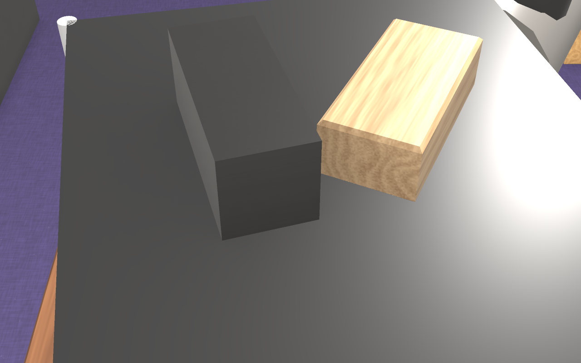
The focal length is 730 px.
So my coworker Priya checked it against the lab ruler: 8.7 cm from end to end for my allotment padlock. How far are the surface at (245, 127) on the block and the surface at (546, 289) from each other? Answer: 9.8 cm
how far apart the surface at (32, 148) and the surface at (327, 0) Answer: 158.3 cm
